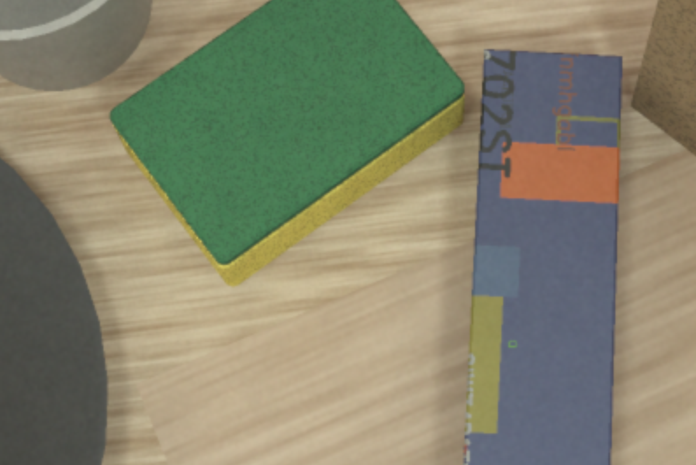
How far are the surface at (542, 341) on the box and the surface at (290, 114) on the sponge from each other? ~4.3 inches
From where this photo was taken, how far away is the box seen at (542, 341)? ~23.1 inches
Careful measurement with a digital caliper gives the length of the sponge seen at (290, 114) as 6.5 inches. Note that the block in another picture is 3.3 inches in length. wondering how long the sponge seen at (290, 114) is 6.5 inches
